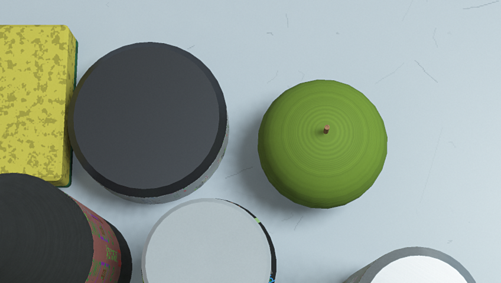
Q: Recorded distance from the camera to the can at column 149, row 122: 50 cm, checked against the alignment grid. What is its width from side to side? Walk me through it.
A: Distance from the camera ≈ 50.0 cm (from the question)
Edge pixels: (92, 65), (207, 180)
Span in pixels = √((207 − 92)² + (180 − 65)²) = 163 px
Focal length ≈ 920 px
Real span = distance from the camera × span in pixels ÷ focal length = 50.0 × 163 ÷ 920 = 8.9 cm
